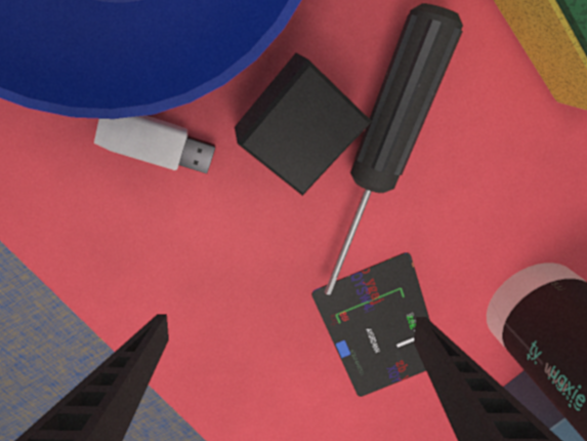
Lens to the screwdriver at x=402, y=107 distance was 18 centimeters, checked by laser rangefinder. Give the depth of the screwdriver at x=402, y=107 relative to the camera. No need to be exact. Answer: 18 centimeters
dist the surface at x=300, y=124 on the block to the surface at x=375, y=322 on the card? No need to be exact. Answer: 14 centimeters
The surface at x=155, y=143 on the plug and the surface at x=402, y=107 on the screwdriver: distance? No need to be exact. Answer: 11 centimeters
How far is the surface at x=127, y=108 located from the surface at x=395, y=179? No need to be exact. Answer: 12 centimeters
